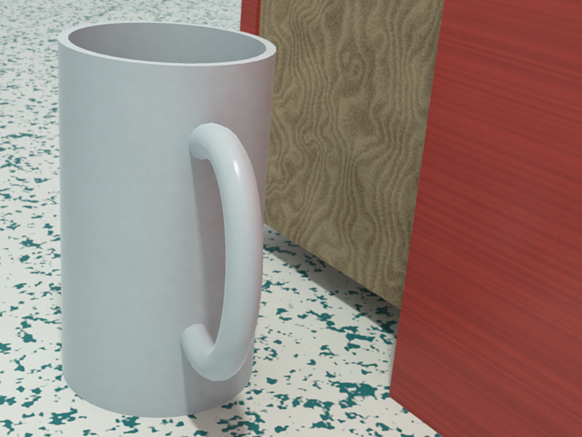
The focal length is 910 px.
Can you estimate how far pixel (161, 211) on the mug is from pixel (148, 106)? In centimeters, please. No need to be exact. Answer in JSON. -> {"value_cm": 3}
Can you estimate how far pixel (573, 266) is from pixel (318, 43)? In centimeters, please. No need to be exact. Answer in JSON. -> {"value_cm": 16}
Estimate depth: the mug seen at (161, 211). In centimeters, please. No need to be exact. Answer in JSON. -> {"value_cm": 26}
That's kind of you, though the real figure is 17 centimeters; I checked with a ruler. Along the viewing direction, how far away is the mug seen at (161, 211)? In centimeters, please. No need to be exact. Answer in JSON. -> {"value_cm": 17}
